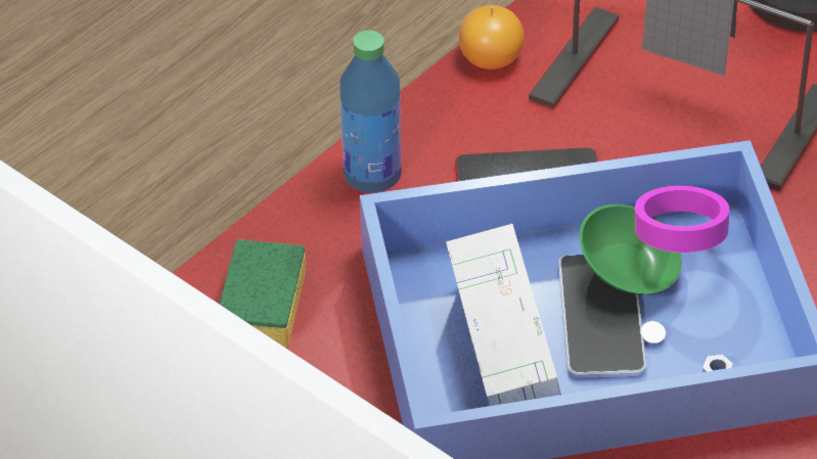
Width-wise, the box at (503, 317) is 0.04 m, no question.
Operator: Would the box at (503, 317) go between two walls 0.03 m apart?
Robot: nope
